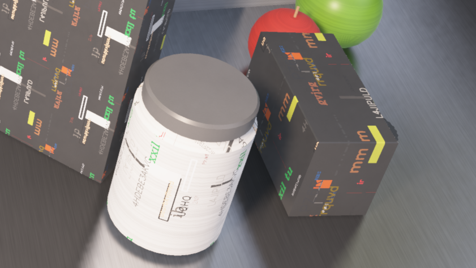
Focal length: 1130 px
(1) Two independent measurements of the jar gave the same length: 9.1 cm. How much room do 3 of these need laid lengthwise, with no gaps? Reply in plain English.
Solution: Going by the figure you gave, it's 27.3 cm.
